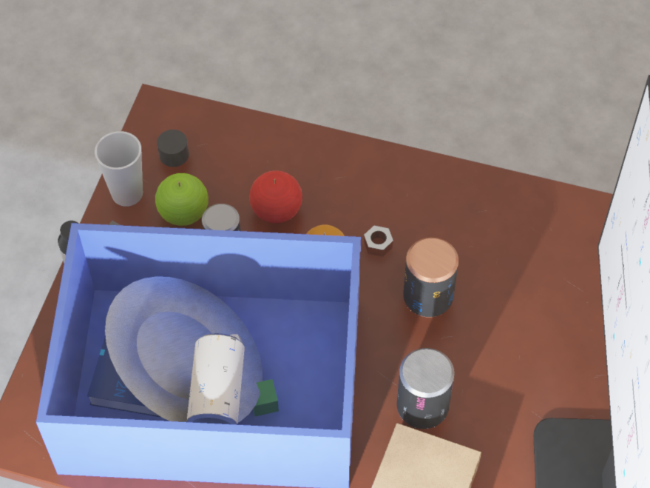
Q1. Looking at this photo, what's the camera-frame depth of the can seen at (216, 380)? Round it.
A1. 1.9 m

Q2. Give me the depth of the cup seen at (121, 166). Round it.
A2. 2.2 m

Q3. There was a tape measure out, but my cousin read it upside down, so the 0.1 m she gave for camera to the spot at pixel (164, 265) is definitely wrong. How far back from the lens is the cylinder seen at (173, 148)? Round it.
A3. 2.2 m

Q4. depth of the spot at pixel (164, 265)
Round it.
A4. 2.1 m

